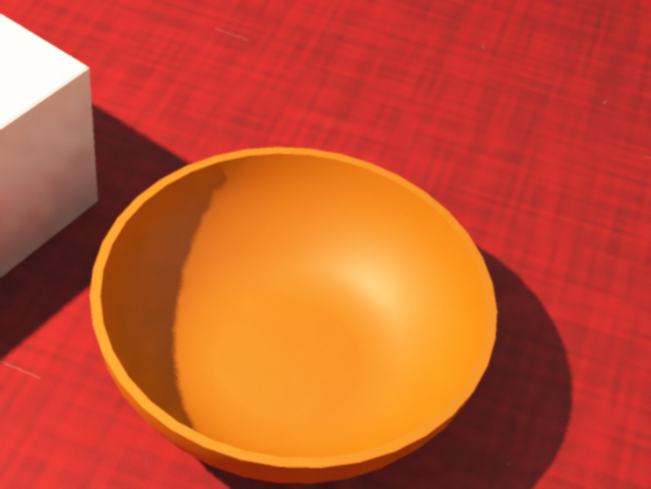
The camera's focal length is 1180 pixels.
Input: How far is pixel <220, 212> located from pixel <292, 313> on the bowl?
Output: Estimated: 0.043 m.
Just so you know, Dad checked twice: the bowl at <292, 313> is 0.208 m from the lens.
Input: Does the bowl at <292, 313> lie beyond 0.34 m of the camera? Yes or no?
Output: no
